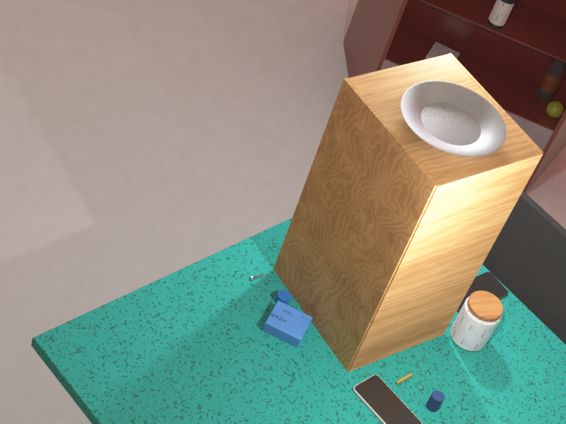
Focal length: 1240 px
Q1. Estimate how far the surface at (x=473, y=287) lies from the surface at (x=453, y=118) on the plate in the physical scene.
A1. Going straight from the surface at (x=453, y=118) on the plate to the surface at (x=473, y=287) covers 2.1 feet.

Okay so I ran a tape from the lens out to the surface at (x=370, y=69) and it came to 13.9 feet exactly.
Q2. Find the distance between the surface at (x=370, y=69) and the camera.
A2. The surface at (x=370, y=69) sits 13.9 feet from the camera.

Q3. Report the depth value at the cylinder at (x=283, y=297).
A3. The camera sees the cylinder at (x=283, y=297) at a depth of 9.2 feet.

